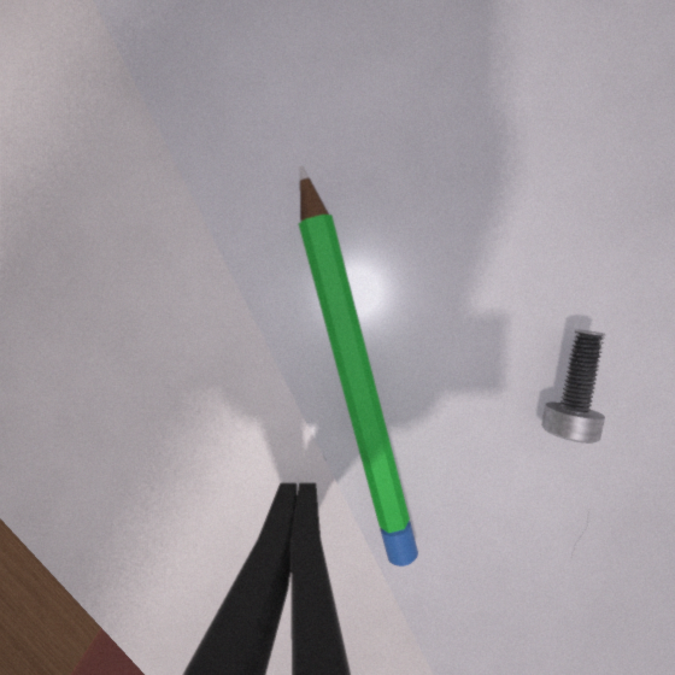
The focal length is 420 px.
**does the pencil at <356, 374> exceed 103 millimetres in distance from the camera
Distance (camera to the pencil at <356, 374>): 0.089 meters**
No

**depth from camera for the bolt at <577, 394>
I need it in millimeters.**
Approx. 90 millimetres

